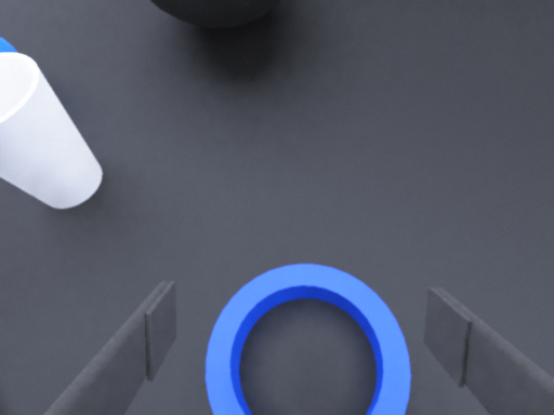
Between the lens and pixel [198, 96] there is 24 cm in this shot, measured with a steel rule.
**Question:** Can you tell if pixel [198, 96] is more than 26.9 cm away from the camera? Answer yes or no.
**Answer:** no

